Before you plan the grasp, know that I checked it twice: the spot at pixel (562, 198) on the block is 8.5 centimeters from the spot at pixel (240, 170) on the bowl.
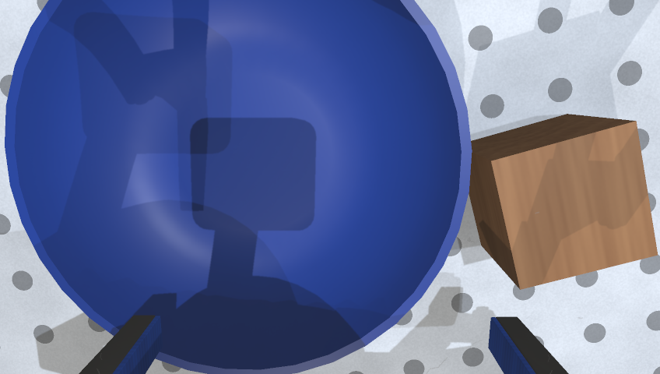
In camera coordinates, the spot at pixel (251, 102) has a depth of 13.1 centimeters.
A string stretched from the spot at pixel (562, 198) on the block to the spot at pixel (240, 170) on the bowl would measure 8.5 centimeters.
